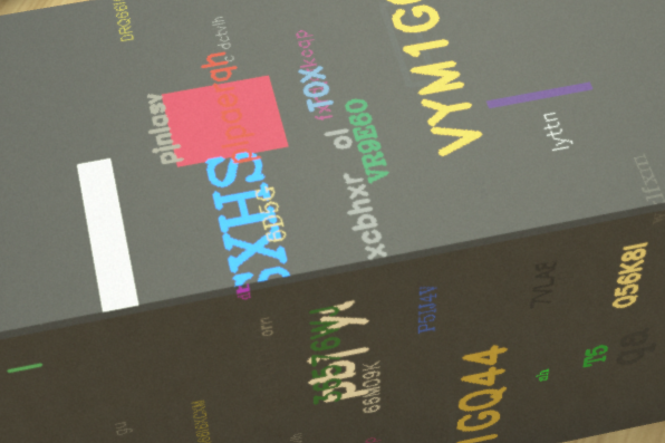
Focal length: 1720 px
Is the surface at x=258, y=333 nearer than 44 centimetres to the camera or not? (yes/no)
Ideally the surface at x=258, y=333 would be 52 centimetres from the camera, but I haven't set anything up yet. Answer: yes
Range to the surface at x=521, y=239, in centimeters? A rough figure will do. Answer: ~26 centimetres
